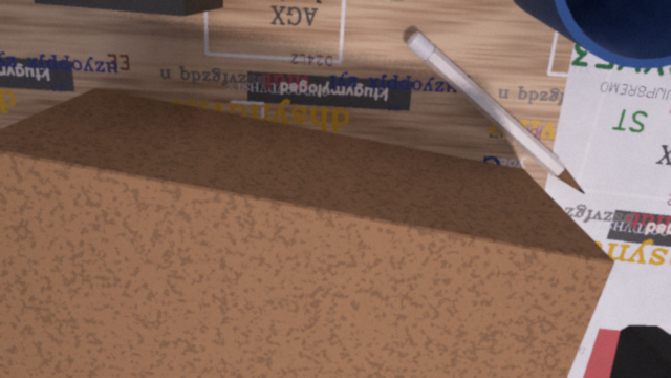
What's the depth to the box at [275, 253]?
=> 185 millimetres
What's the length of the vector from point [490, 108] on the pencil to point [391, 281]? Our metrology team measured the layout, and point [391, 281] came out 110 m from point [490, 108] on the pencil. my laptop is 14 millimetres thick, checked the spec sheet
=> It looks closer to 113 millimetres, so I'd double-check that 110 m.
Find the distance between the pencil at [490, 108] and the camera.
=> 261 millimetres
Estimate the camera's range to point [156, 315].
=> 194 millimetres
